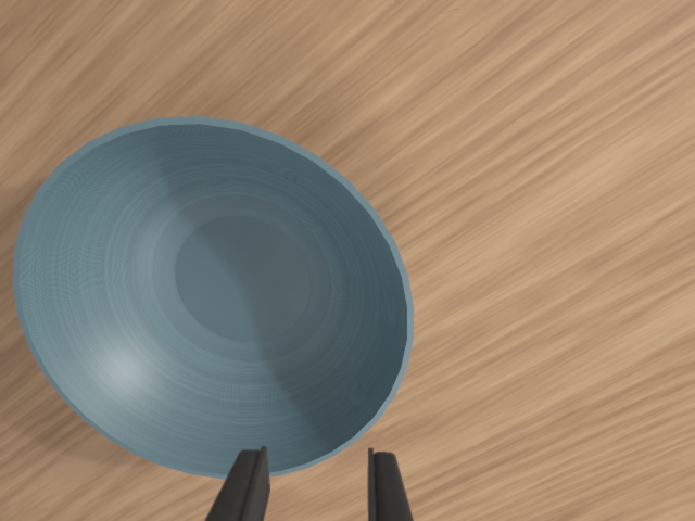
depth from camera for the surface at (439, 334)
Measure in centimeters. 26.8 cm
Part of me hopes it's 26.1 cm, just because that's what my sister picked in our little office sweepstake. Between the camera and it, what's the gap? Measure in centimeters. 26.8 cm
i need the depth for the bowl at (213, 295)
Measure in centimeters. 26.1 cm
